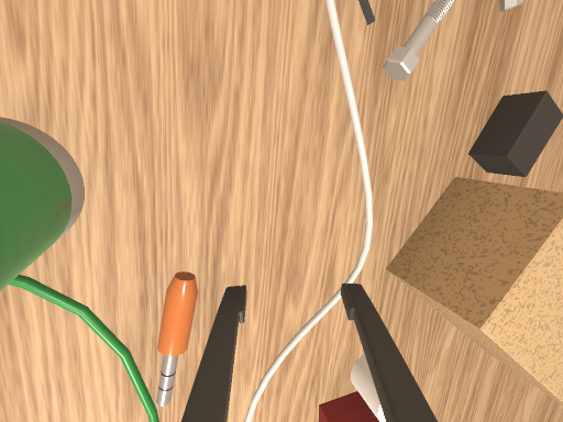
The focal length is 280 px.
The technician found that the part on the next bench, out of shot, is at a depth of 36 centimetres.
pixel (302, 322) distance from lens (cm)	16
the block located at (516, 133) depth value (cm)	15
